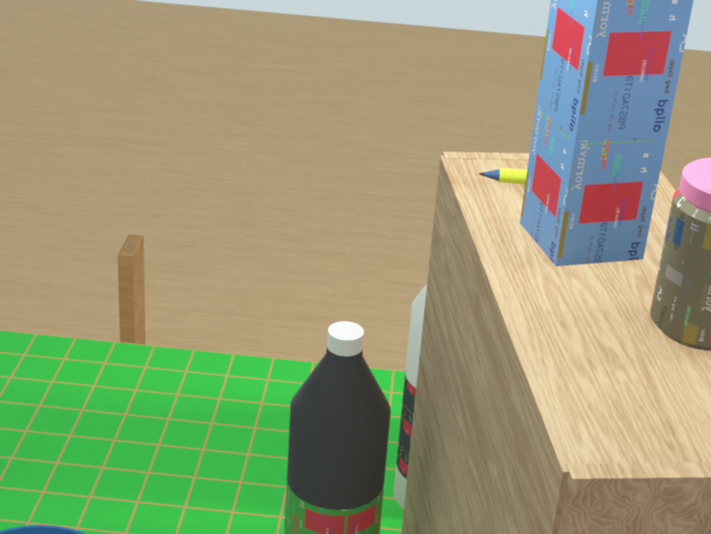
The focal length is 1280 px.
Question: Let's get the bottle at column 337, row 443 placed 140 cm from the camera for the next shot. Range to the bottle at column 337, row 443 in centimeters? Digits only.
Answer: 108

